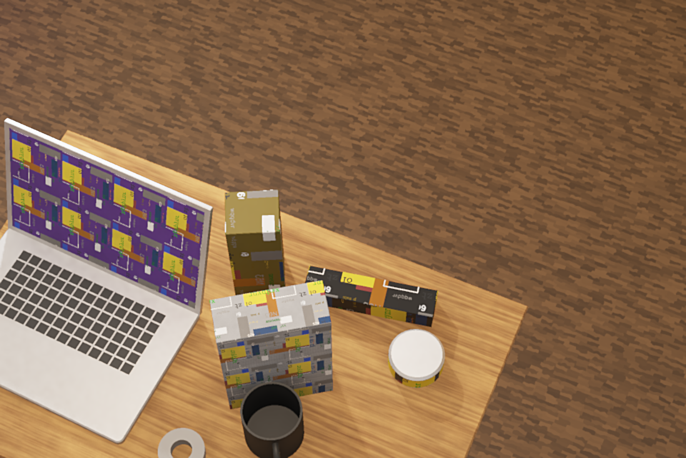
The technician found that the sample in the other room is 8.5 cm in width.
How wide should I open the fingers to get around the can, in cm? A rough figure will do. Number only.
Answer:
8
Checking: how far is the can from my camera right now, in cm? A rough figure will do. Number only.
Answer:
190
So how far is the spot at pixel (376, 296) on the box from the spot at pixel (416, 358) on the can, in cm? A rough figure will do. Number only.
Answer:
12
